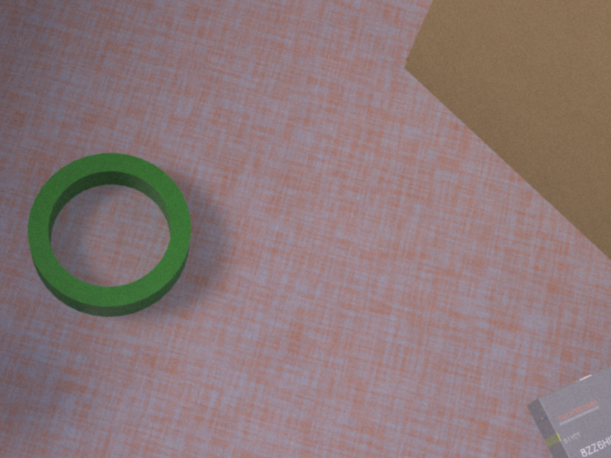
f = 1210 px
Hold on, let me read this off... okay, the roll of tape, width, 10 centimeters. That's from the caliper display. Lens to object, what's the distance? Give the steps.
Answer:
Real size ~ 10.0 cm (from the question)
Opposite edges: (28, 234), (190, 234)
Size in the image = 190 - 28 = 162 px
Depth = focal length * real size / size in the image = 1210 * 10.0 / 162 = 74.7 cm
